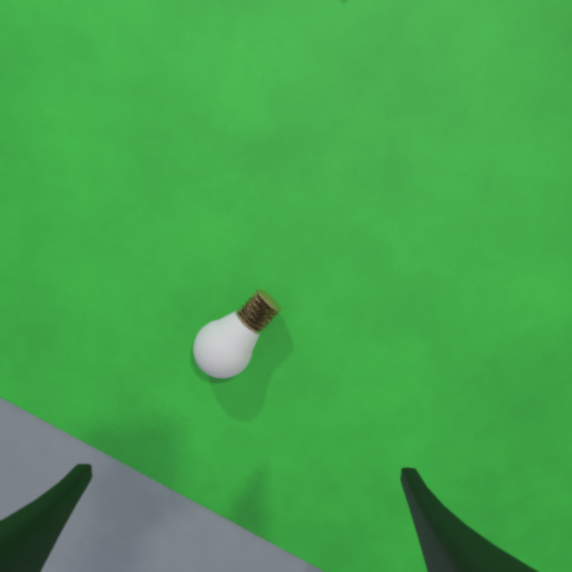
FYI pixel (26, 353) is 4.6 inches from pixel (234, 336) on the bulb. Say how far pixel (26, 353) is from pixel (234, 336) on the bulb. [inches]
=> That's given as 4.6 inches.
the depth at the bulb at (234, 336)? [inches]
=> 9.5 inches from the camera.
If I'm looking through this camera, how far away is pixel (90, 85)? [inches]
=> It's 9.7 inches away.
